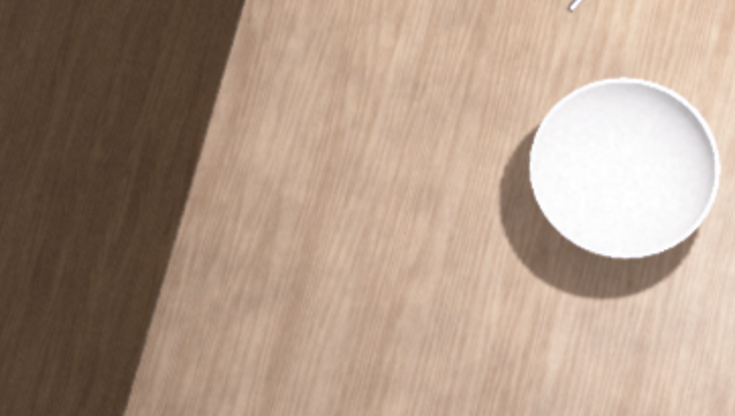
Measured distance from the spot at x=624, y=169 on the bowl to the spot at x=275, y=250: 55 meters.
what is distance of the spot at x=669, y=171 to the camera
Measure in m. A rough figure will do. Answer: Roughly 2.7 meters.
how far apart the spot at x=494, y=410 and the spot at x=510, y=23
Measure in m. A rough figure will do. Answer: Looks like 0.4 meters.
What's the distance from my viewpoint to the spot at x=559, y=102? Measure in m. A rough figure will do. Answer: Roughly 2.7 meters.
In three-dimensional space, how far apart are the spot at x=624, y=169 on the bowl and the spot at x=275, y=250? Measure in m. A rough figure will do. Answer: I think there's been a mix-up: it looks like 0.3 meters, not 55 meters.
